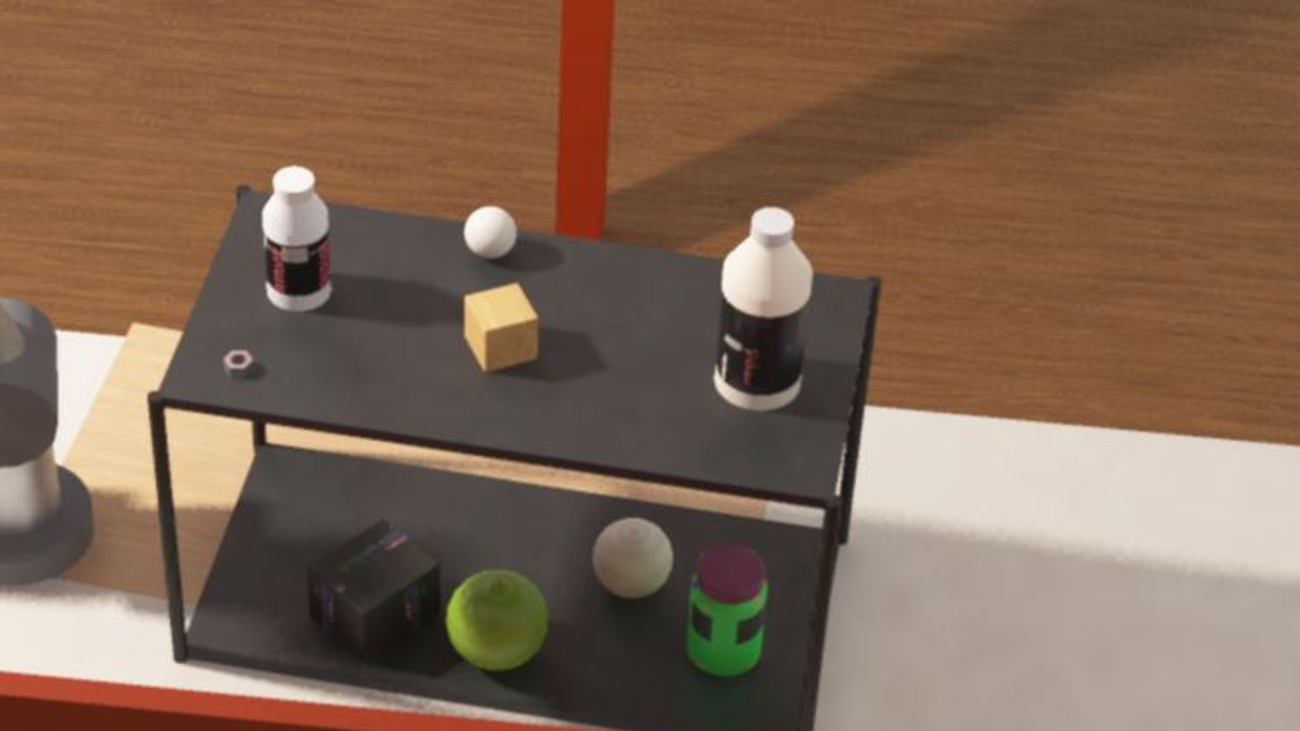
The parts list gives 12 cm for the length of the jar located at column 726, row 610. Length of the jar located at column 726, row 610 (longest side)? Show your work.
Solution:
True size ≈ 12.0 cm (given)
There's nothing to calculate: the length is 12.0 cm.
